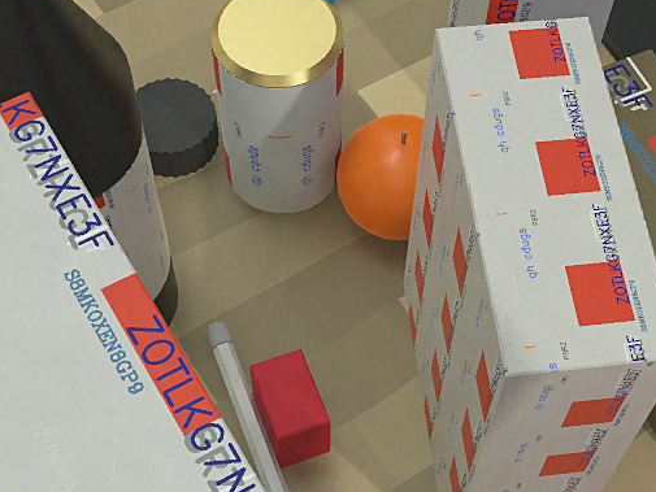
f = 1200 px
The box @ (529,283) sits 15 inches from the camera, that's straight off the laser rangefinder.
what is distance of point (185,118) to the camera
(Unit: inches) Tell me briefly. The range from the camera to point (185,118) is 24.5 inches.
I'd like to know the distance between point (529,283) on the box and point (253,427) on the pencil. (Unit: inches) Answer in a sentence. A string stretched from point (529,283) on the box to point (253,427) on the pencil would measure 8.1 inches.
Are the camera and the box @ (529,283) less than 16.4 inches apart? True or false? true
